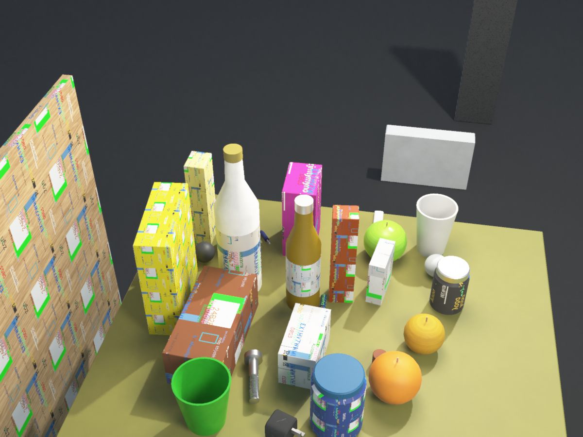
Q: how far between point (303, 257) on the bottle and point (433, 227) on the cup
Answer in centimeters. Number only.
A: 28
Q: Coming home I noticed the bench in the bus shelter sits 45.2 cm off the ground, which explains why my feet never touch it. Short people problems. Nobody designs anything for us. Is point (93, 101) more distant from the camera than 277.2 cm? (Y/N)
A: Y
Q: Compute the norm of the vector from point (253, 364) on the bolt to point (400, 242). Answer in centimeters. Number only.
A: 36.8
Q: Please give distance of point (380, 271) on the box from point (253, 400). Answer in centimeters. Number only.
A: 31
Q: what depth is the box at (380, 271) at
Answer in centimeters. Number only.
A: 126.6
